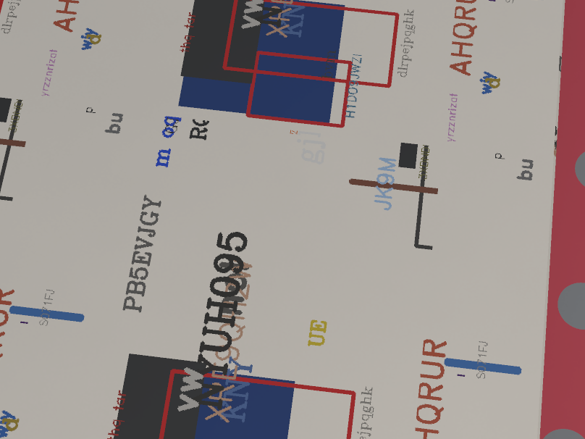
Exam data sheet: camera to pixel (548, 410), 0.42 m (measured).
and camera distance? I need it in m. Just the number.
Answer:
0.42
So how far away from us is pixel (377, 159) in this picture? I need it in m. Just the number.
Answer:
0.395
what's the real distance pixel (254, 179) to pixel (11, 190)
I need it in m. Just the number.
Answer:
0.064
